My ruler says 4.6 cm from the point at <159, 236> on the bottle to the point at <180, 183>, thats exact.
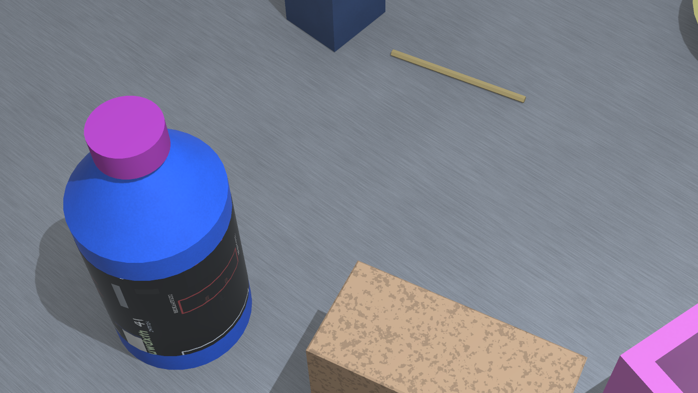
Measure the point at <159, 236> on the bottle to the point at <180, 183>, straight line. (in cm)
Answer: 4.6 cm
